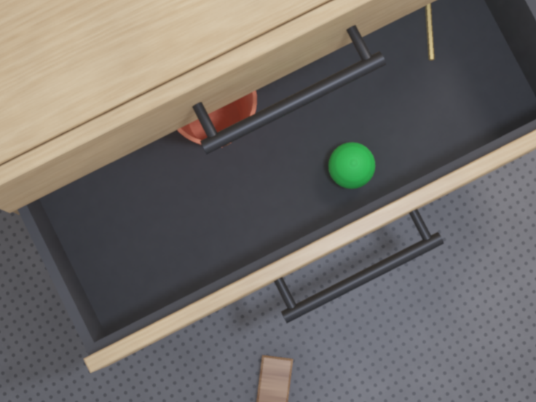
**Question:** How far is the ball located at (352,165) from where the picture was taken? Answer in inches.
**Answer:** approximately 42.5 inches

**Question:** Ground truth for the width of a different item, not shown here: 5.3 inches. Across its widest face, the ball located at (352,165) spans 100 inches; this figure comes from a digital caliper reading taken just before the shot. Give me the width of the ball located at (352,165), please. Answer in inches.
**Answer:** I think there's been a mix-up: it looks like 1.5 inches, not 100 inches.

